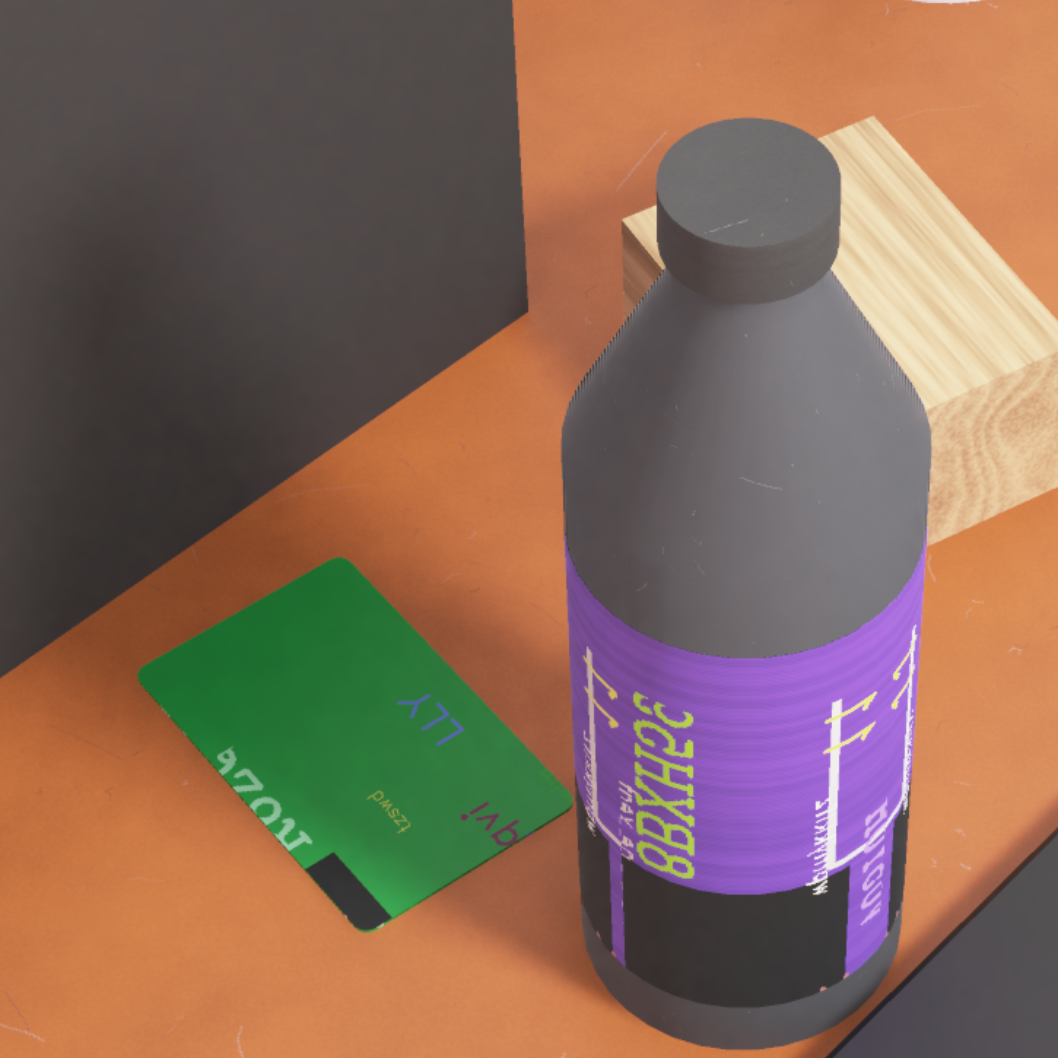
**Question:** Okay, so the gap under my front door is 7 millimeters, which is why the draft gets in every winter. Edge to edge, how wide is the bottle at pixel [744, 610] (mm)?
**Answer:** 63 millimeters.

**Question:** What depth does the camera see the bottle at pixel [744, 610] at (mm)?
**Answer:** 658 millimeters.

